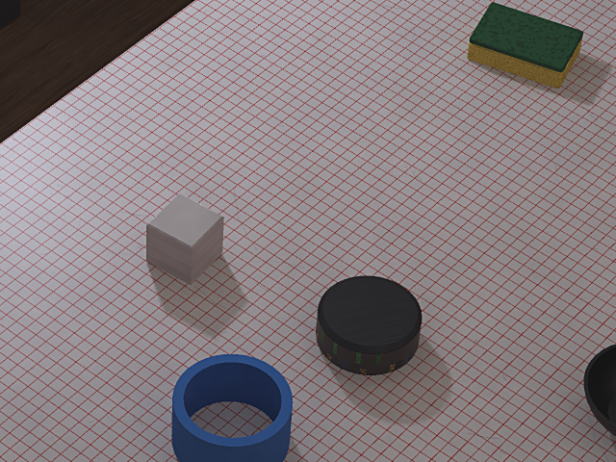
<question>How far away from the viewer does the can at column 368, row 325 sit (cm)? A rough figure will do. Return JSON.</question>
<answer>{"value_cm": 185}</answer>
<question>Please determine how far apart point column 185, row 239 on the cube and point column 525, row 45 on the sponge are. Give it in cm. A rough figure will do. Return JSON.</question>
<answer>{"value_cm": 41}</answer>
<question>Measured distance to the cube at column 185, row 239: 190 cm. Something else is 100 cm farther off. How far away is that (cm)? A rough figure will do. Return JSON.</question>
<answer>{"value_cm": 290}</answer>
